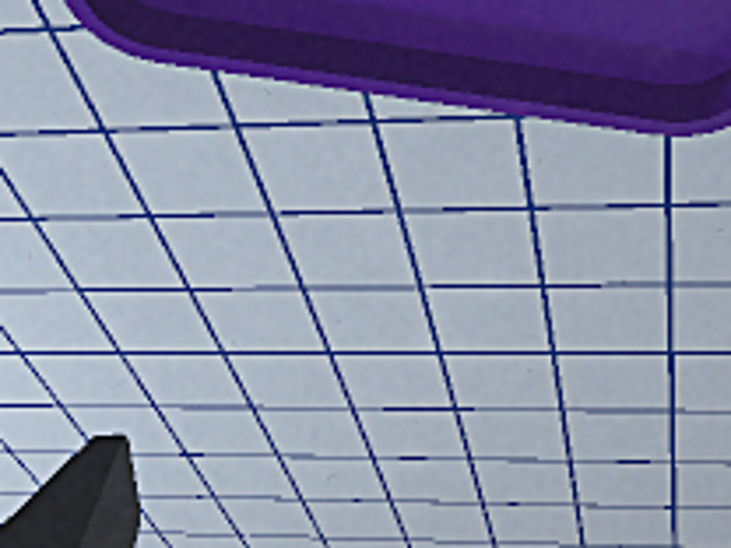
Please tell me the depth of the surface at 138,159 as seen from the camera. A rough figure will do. I'd say 44 cm.
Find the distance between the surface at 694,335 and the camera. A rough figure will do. Around 48 cm.
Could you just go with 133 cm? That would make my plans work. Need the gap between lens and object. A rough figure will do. It's roughly 48 cm from the lens.
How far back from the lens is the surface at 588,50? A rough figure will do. The camera is 36 cm from the surface at 588,50.
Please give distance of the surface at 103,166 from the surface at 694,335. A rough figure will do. Approximately 25 cm.
